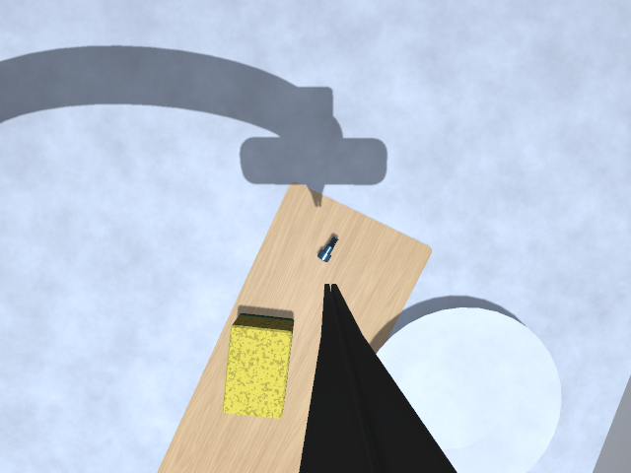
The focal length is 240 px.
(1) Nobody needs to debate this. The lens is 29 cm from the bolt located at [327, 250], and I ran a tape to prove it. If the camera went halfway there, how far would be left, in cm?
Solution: 14.5 centimetres
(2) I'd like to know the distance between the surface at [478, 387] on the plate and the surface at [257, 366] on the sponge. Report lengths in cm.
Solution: 29.5 centimetres
